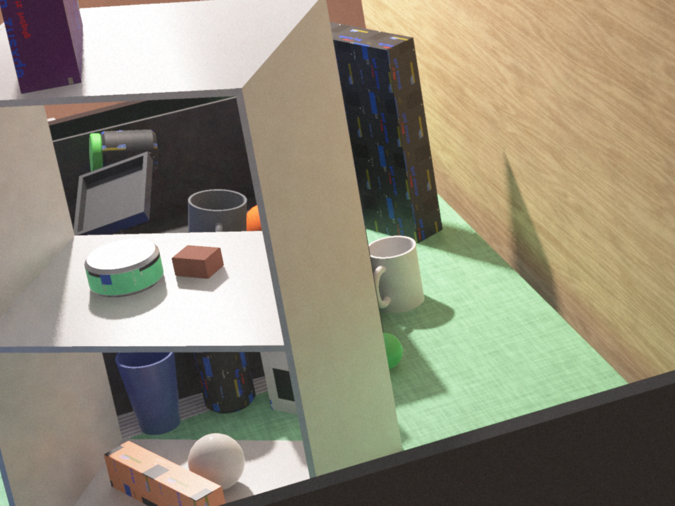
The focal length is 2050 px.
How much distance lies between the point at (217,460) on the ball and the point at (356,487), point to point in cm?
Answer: 75
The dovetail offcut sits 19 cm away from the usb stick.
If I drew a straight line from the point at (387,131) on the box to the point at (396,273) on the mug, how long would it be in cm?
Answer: 26
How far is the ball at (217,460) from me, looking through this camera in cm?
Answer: 237
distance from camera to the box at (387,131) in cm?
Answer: 292
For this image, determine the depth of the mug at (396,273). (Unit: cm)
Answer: 275
